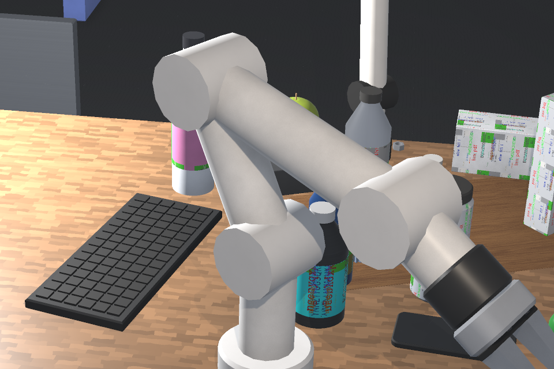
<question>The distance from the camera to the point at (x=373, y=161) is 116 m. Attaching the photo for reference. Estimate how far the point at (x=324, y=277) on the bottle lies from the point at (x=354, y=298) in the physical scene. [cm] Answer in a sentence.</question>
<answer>It's about 11 centimetres.</answer>
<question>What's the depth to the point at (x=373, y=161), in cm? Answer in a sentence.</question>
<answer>About 116 centimetres, going by the photo. Is 116 m a typo?</answer>
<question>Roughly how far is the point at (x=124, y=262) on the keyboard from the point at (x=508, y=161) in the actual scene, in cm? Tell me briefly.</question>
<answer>Straight line: 61 centimetres.</answer>
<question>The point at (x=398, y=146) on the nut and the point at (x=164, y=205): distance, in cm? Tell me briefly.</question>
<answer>Close to 41 centimetres.</answer>
